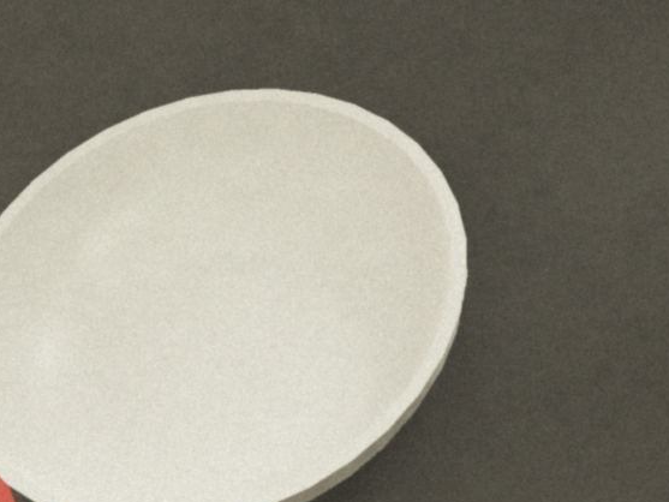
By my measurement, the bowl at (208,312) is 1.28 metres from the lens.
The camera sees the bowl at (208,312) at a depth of 1.28 metres.
